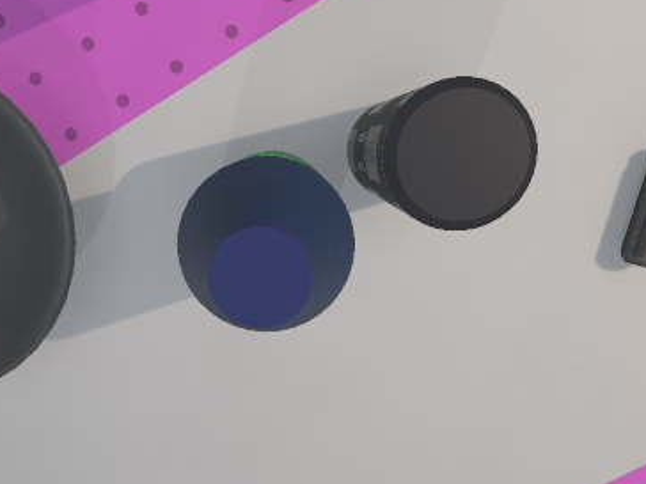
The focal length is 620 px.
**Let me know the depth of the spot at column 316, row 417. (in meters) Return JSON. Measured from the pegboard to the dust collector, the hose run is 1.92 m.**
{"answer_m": 0.37}

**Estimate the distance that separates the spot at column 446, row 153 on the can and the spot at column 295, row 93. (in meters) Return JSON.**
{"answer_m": 0.15}

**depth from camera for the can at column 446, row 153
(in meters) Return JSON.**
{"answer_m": 0.22}

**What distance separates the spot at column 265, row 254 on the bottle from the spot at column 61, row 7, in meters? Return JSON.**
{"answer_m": 0.24}

